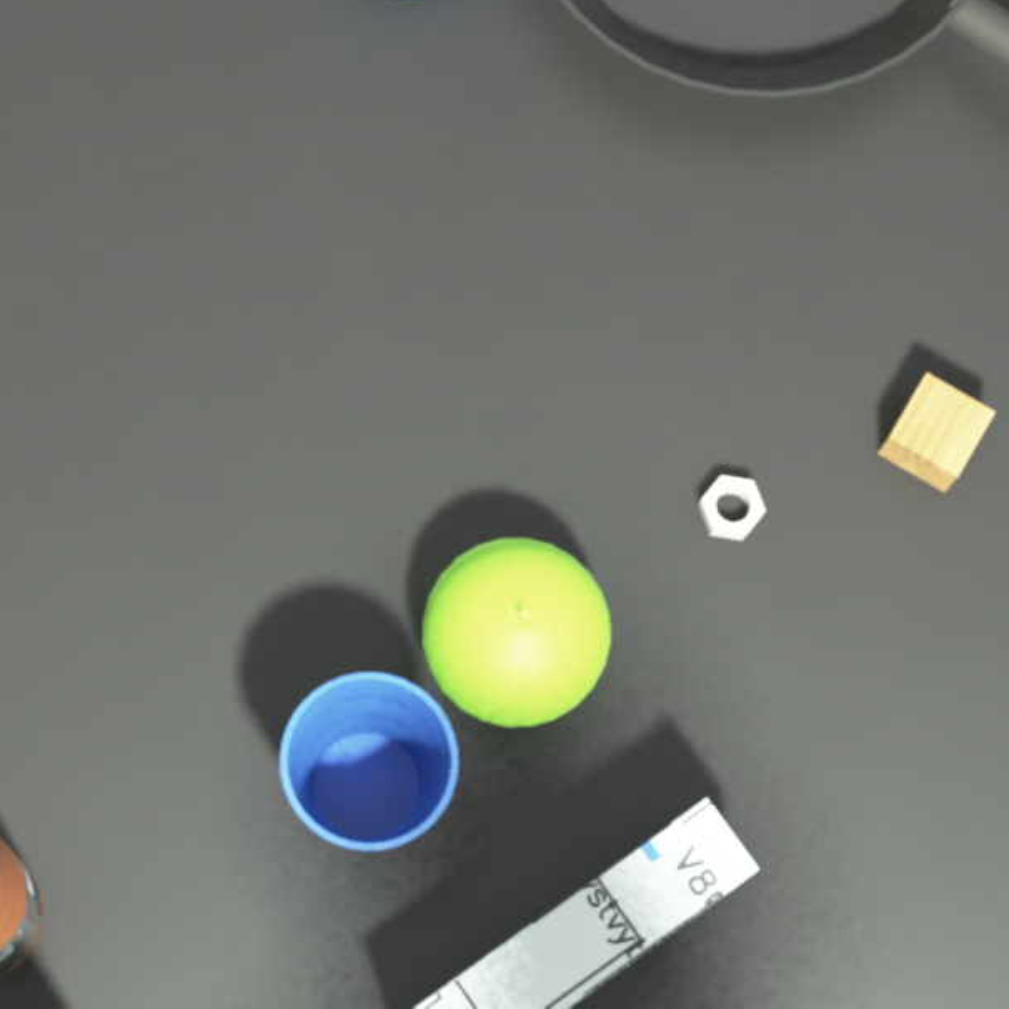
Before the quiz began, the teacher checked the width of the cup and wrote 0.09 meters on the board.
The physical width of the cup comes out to 0.09 meters.
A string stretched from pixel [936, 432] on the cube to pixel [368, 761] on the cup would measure 0.35 meters.
